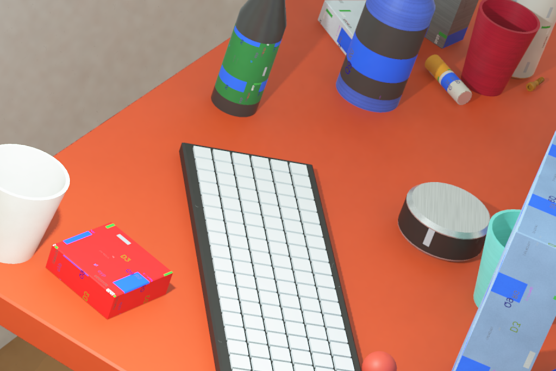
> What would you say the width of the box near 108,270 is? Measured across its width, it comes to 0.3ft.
Based on your figure, 0.3ft.
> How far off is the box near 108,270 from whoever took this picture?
7.4ft.
